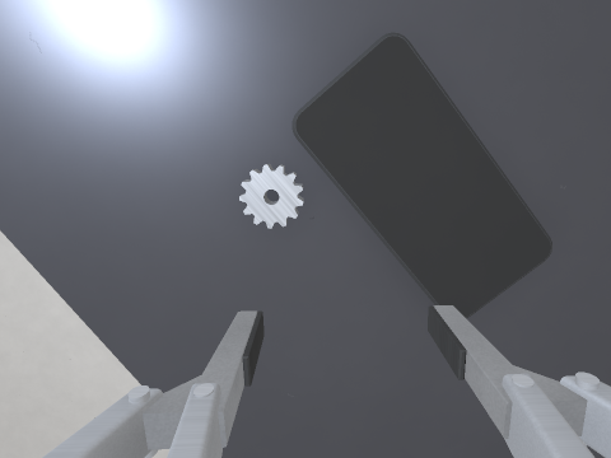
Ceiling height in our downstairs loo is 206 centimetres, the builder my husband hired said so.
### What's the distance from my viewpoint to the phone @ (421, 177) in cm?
19

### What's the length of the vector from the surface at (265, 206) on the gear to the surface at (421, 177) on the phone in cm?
8

